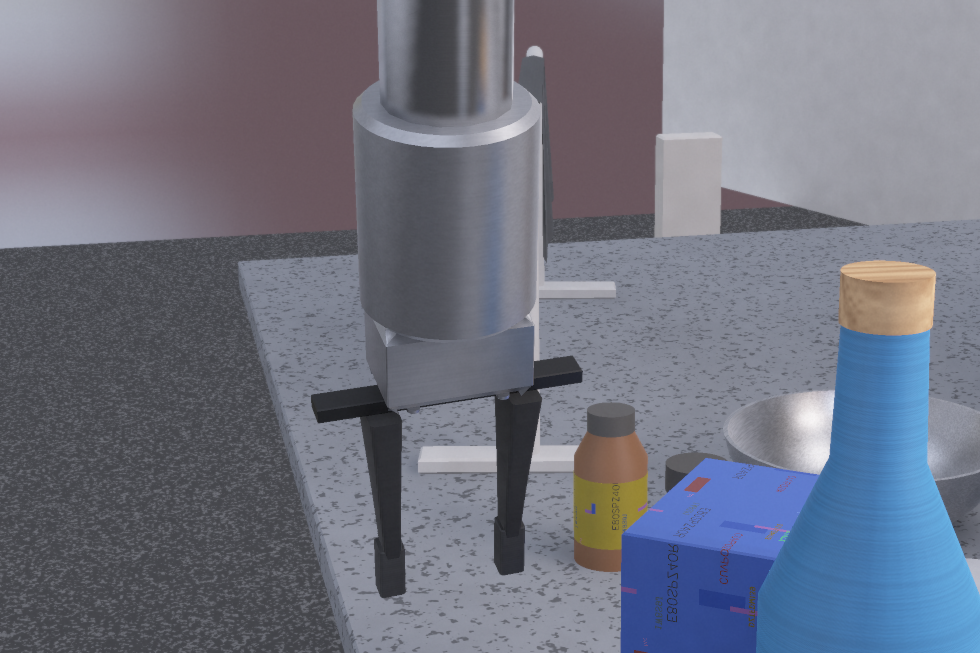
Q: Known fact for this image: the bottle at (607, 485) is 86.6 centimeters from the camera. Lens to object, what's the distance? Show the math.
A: Distance from the camera ≈ 86.6 cm (as stated)
Answer: 86.6 cm
